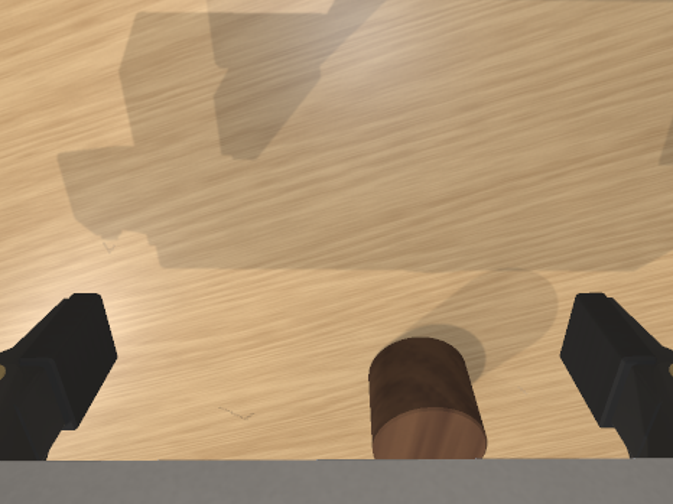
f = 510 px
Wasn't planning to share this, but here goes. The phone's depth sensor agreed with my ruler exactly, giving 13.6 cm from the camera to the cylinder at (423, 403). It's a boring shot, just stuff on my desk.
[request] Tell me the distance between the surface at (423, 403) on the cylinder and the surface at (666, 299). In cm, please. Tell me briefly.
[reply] Straight line: 8.1 centimetres.
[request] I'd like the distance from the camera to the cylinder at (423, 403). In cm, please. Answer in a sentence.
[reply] It's 13.6 centimetres away.
